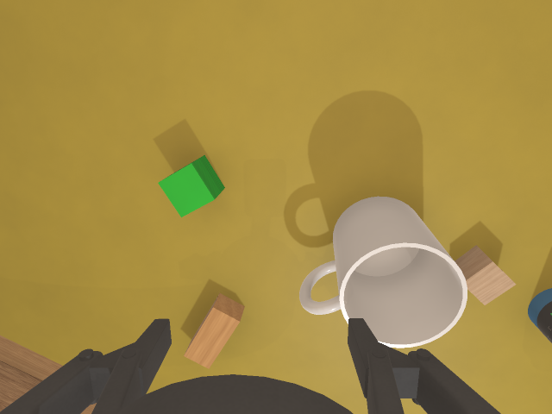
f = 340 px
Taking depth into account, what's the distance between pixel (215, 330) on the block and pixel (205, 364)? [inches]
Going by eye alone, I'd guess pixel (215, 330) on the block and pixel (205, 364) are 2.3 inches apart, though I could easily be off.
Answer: 1.9
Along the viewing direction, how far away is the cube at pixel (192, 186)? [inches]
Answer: 11.4
